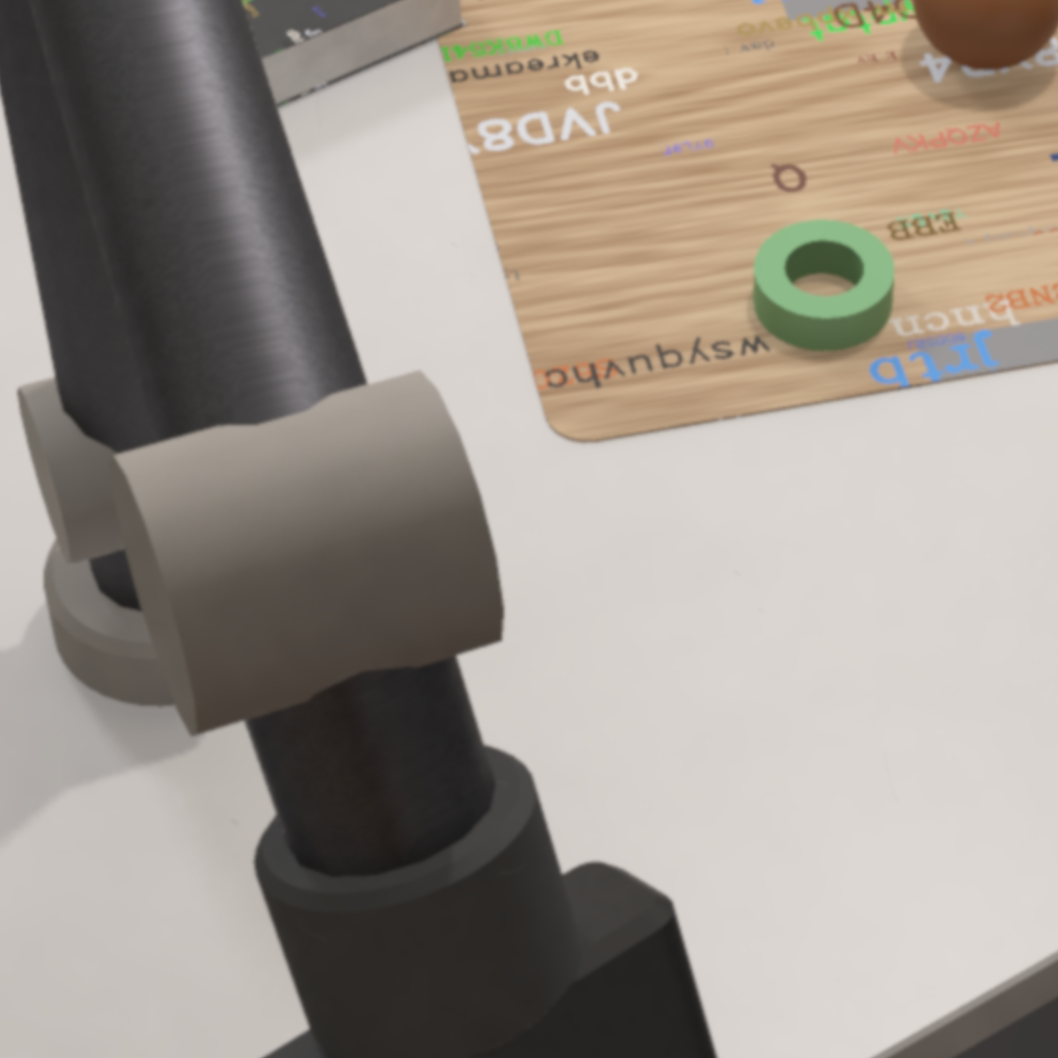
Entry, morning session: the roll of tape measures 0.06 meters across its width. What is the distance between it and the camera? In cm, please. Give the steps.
Physical size = 6.0 cm (as stated)
Opposite edges: (753, 286), (893, 286)
Size in pixels = 893 - 753 = 140 px
Focal length ≈ 3460 px
Distance = focal length × physical size / size in pixels = 3460 × 6.0 / 140 = 148.3 cm
